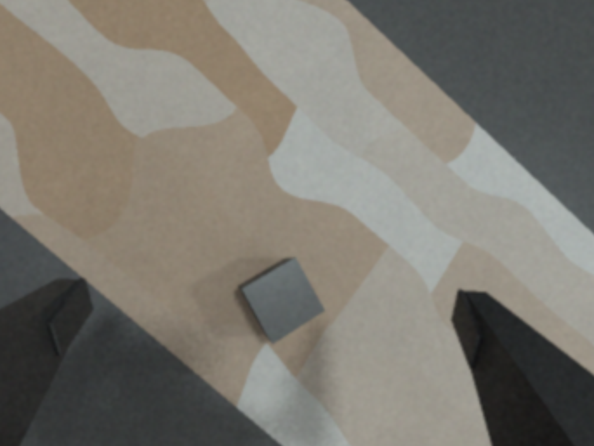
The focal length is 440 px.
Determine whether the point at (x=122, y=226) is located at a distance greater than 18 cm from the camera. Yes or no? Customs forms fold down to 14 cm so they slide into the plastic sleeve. yes
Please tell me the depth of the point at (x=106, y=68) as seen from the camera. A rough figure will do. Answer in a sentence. The point at (x=106, y=68) sits about 24 cm away.
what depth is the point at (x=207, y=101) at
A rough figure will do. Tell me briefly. Around 25 cm.
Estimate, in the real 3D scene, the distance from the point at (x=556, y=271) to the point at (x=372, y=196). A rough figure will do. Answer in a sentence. That's roughly 13 cm.
